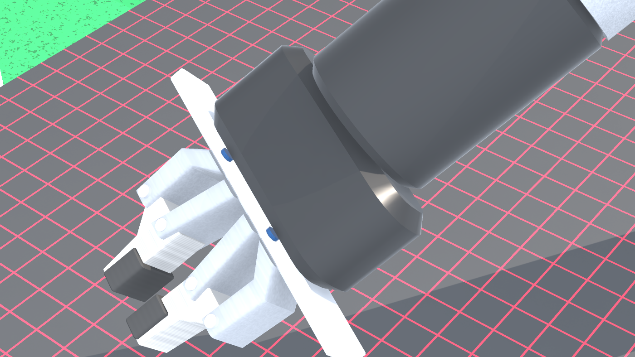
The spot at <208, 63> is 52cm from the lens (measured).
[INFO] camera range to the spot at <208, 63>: 52cm.
